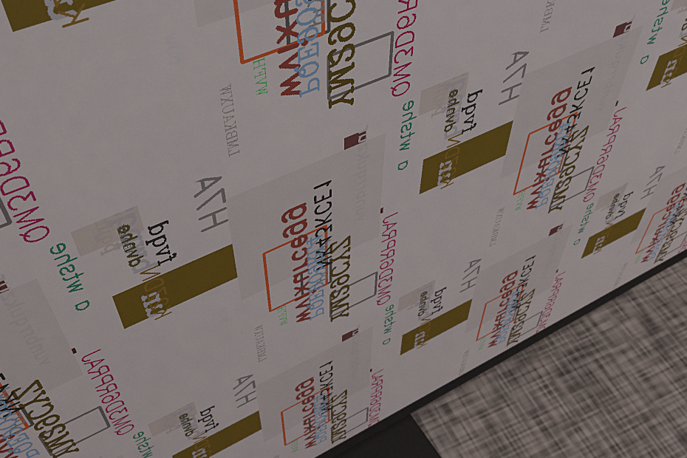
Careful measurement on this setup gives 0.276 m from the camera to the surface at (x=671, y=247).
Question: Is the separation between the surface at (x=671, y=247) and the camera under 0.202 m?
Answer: no

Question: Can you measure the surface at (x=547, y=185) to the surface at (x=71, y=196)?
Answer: 0.119 m

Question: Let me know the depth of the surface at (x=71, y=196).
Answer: 0.117 m

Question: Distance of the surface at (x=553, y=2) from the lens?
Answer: 0.147 m

